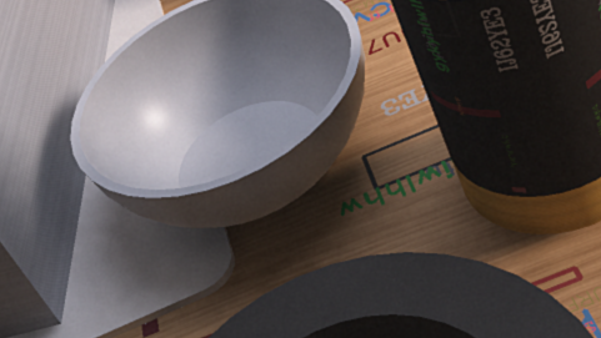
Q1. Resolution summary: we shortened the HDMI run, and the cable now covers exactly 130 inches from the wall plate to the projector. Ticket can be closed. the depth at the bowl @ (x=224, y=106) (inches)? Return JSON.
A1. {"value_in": 15.4}

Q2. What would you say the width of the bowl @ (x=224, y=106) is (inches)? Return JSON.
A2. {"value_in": 3.5}

